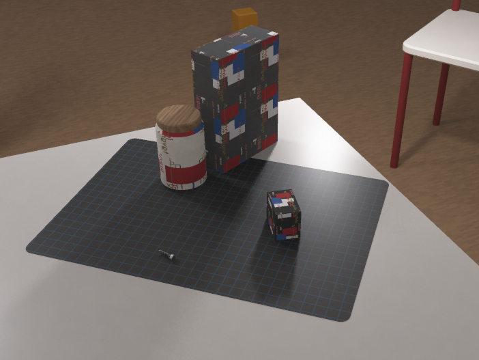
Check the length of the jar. 14.2 cm.
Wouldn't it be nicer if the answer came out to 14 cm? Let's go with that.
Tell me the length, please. 14.2 cm.
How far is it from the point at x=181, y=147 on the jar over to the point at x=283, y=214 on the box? 21.2 cm.
